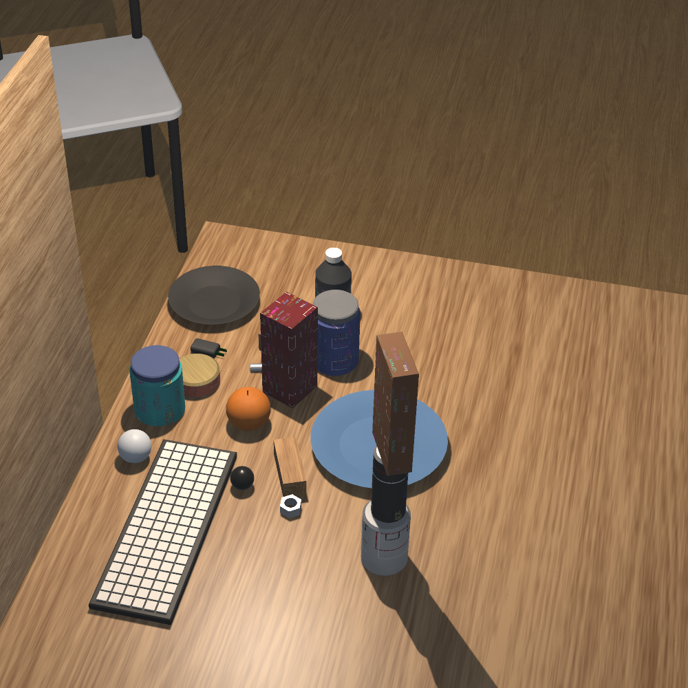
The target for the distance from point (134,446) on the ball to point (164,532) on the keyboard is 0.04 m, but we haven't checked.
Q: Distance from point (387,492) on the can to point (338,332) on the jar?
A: 0.45 m
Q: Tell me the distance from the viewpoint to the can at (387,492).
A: 2.04 m
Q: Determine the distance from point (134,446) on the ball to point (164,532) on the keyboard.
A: 0.17 m
